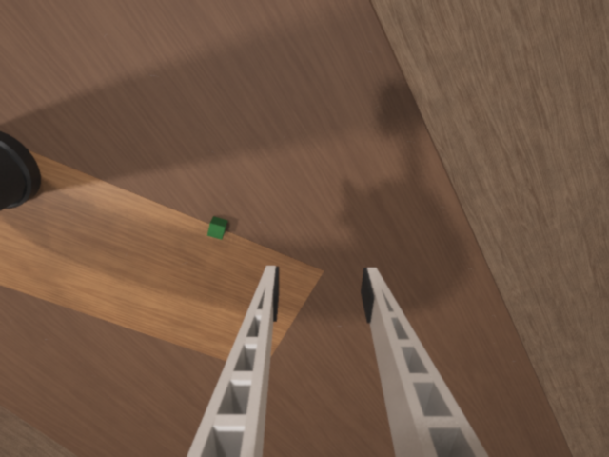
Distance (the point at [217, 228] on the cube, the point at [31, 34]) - 26.1 centimetres.
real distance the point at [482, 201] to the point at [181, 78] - 128.1 centimetres.
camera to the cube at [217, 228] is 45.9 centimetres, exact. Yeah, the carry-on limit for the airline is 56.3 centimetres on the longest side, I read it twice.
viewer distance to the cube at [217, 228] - 45.9 centimetres.
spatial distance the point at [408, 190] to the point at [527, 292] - 150.3 centimetres.
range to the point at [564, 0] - 111.8 centimetres.
